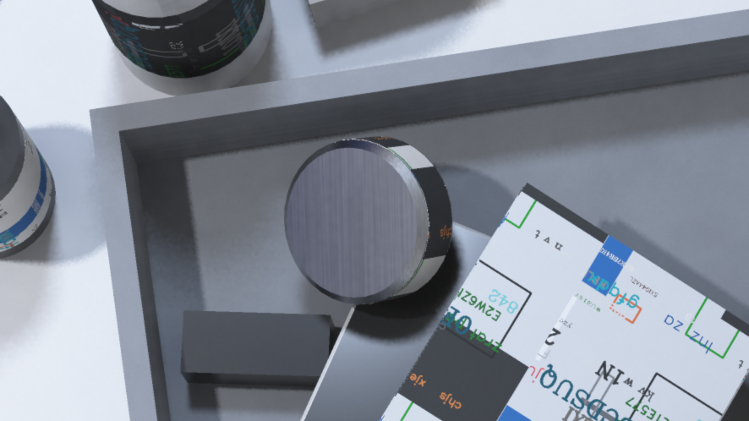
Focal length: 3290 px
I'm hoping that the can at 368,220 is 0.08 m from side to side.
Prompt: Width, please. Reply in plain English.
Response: The width of the can at 368,220 is 0.09 m.

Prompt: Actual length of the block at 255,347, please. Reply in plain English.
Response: The overall length of the block at 255,347 works out to 0.08 m.

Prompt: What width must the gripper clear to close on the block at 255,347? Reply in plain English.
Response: The span of the block at 255,347 from edge to edge is 0.04 m.

